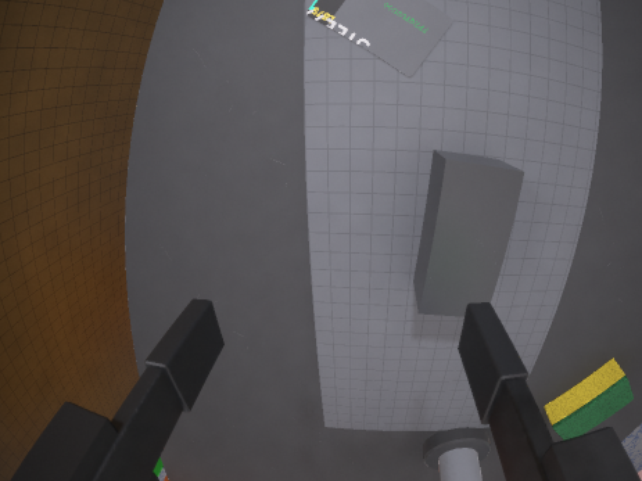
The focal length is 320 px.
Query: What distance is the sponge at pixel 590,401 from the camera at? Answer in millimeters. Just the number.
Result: 235
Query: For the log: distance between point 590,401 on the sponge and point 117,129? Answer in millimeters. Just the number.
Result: 803
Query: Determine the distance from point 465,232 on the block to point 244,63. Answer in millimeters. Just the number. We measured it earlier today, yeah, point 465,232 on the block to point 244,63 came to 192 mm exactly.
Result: 192
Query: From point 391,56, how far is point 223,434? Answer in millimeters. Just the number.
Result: 506
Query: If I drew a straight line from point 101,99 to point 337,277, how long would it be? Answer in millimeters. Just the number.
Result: 473
